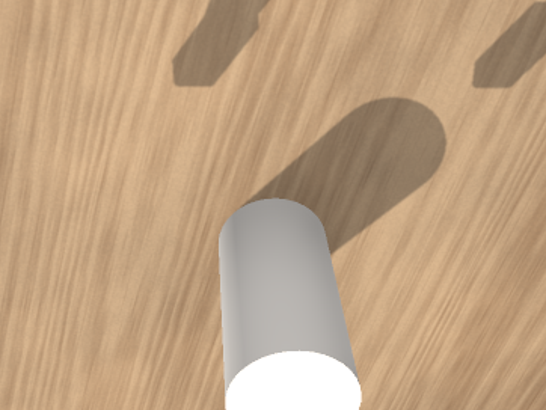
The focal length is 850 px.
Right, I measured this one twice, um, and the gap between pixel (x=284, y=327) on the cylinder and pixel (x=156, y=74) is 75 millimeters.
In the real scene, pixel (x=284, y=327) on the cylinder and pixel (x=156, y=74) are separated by 75 millimeters, point to point.
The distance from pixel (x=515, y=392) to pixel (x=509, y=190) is 85 millimeters.
